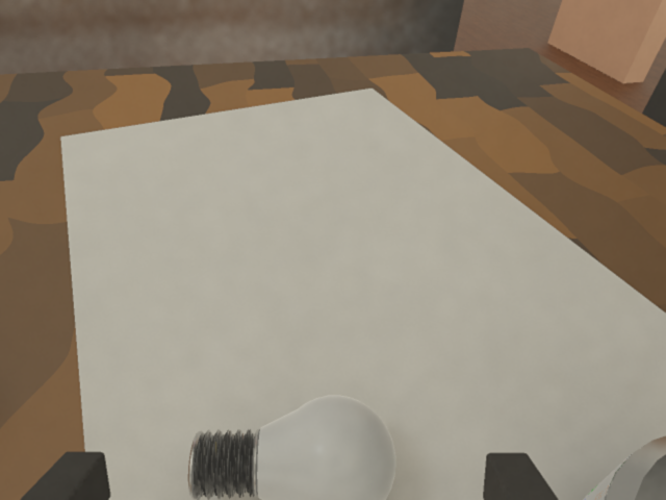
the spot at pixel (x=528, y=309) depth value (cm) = 19
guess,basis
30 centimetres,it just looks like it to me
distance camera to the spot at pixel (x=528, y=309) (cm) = 19
